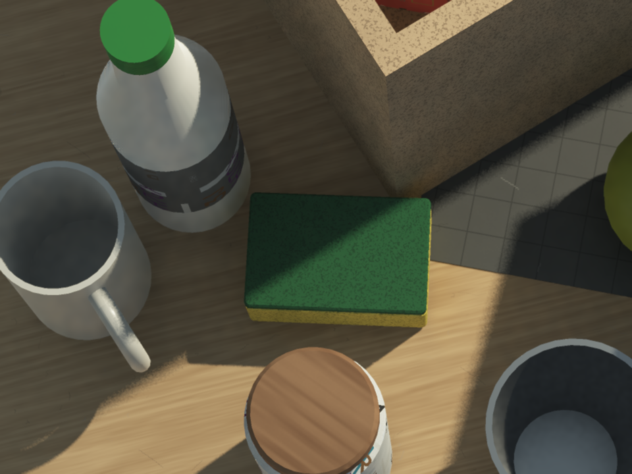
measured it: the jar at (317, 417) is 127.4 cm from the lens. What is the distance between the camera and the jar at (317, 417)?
127.4 cm
